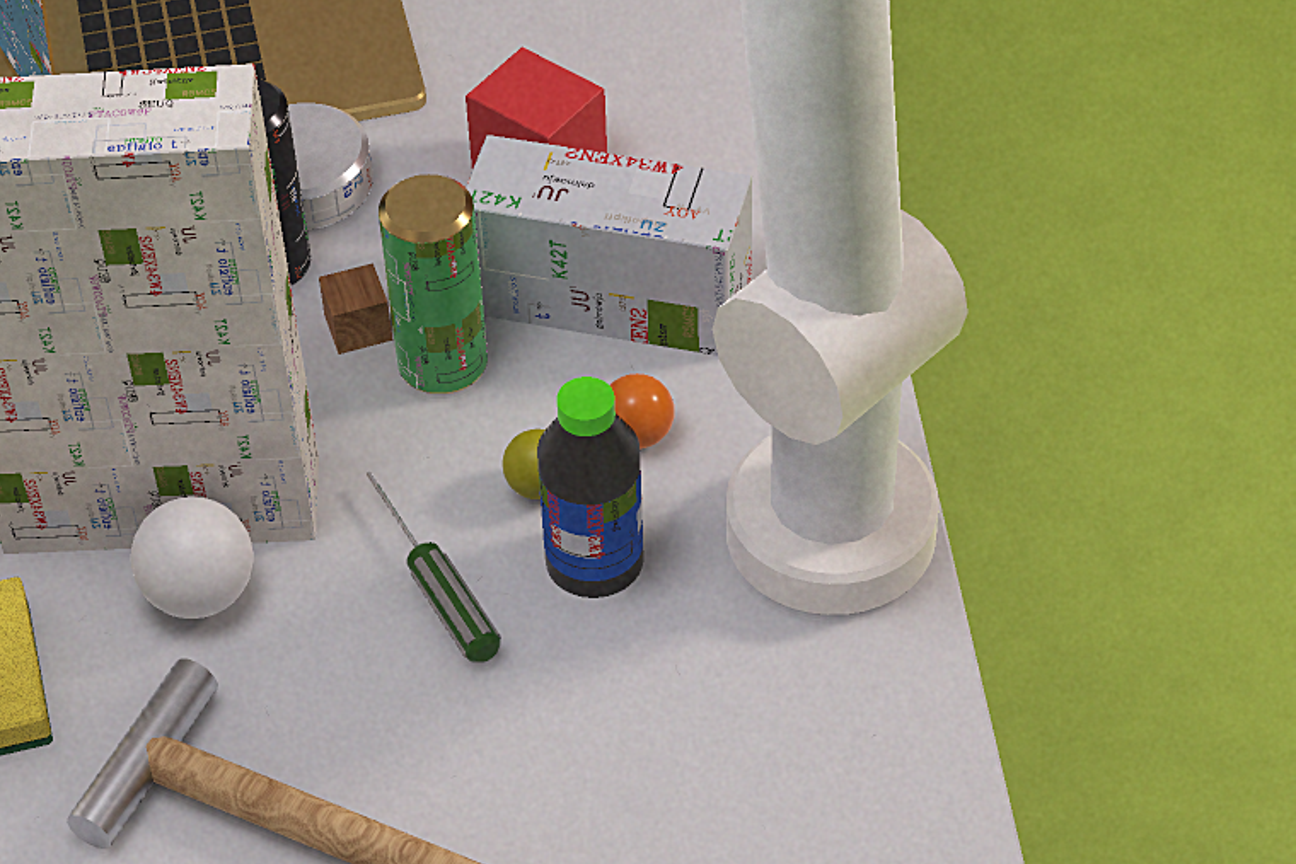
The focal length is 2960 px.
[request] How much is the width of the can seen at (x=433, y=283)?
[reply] Somewhere near 5 cm.
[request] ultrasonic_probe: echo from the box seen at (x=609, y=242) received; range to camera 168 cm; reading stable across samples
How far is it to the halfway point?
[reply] It works out to 84 cm.
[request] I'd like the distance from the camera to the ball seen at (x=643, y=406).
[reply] 165 cm.
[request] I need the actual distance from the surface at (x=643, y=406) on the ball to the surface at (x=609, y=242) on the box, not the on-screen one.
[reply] I get 10 cm.
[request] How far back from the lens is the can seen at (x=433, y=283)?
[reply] Depth: 165 cm.
